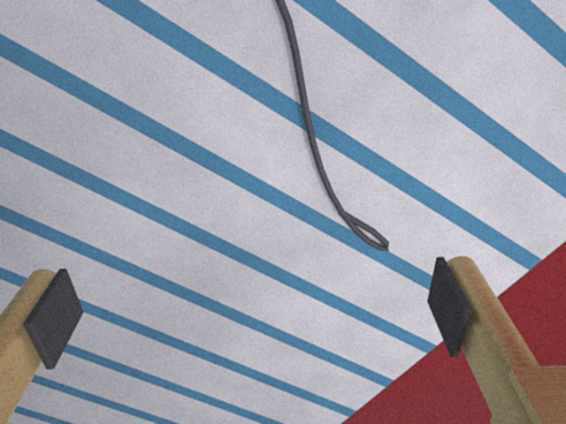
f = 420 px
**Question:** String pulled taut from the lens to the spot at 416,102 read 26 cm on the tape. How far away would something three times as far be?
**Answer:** 78 cm

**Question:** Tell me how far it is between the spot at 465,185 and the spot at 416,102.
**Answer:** 7 cm

